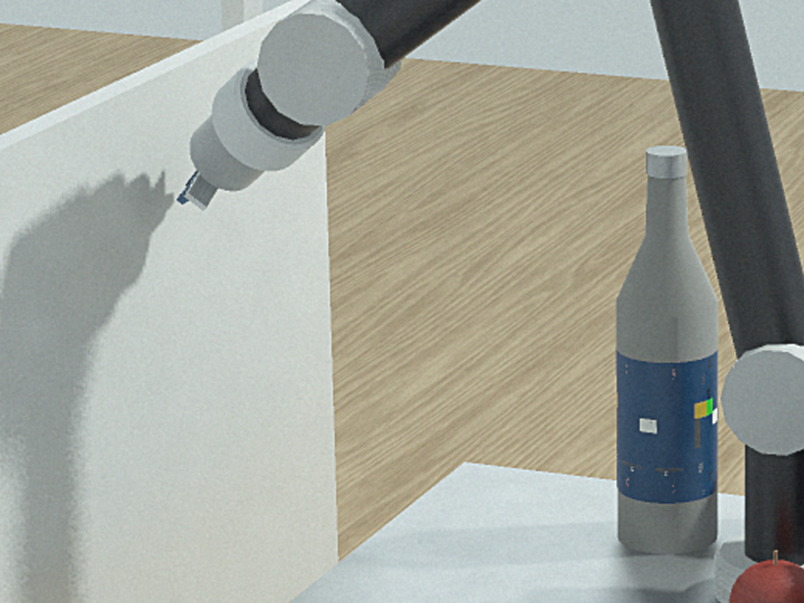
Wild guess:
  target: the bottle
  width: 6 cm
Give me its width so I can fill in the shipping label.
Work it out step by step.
Distance from the camera ≈ 273.2 cm
Opposite edges: (617, 349), (718, 349)
Span in pixels = 718 - 617 = 101 px
Focal length ≈ 3690 px
True span = distance from the camera * span in pixels / focal length = 273.2 * 101 / 3690 = 7.5 cm
